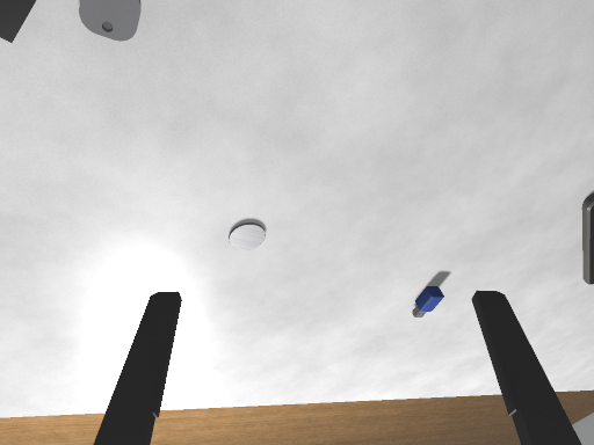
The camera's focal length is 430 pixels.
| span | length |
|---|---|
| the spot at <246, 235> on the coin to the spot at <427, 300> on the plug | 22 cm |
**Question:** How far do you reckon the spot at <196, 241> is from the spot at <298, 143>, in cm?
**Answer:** 10.9 cm

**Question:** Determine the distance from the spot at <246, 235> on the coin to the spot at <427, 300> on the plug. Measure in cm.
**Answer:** 22 cm

